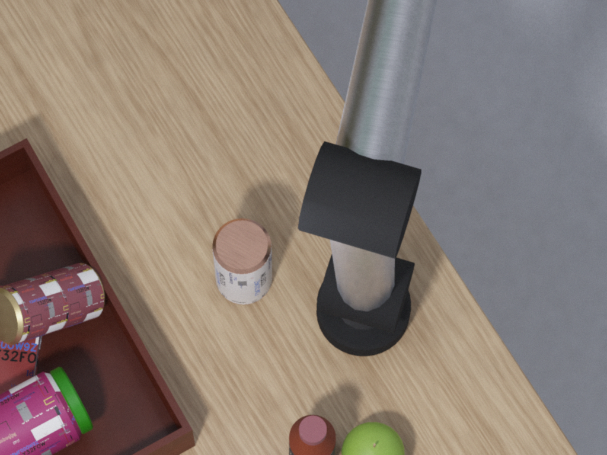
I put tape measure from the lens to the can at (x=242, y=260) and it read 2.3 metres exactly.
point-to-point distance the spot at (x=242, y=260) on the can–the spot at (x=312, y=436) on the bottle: 0.2 metres.
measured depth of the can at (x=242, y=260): 2.3 metres.
